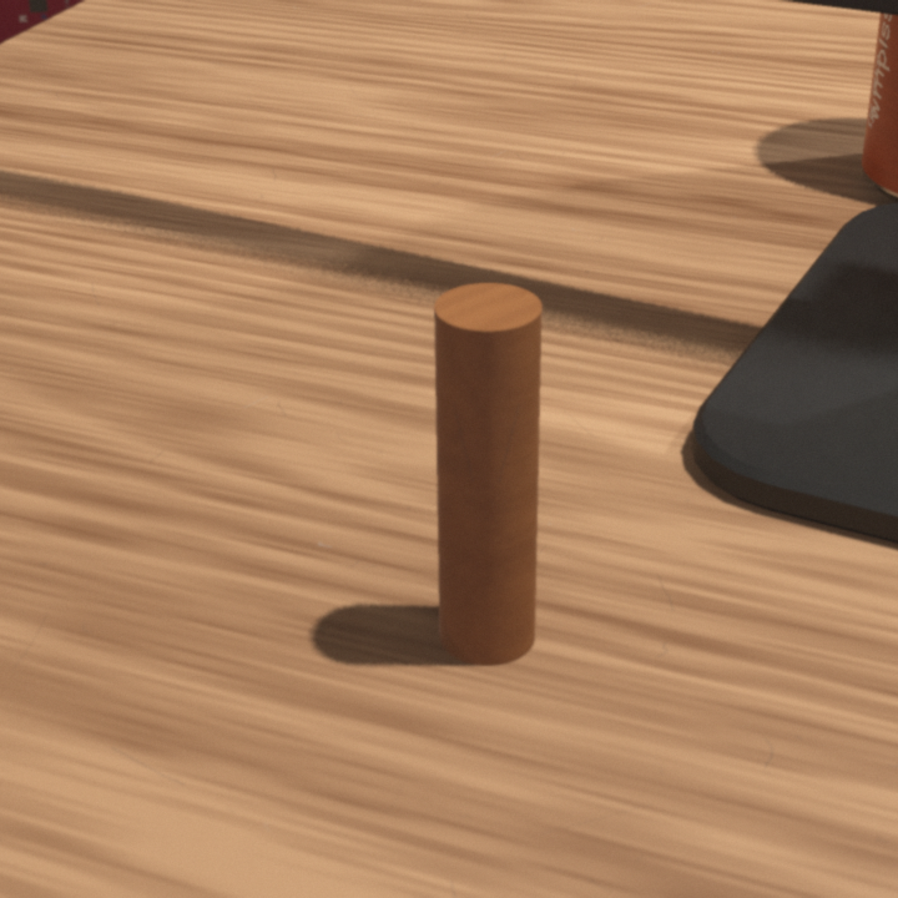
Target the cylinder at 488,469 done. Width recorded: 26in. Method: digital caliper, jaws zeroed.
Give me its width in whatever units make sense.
I think there's been a mix-up: it looks like 0.7in, not 26in.
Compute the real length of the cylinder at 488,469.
approximately 3in
